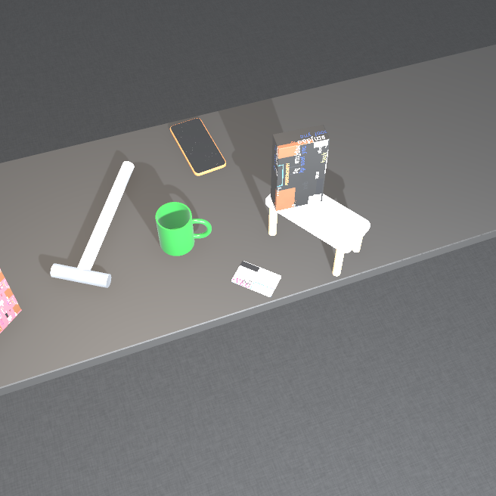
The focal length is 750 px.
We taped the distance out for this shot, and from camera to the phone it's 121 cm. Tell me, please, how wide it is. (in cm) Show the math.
Distance from the camera = 121.0 cm, as given
Edge pixels: (183, 154), (211, 138)
Size in pixels = √((211 - 183)² + (154 - 138)²) = 32 px
Actual size = distance from the camera · size in pixels / focal length = 121.0 · 32 / 750 = 5.2 cm
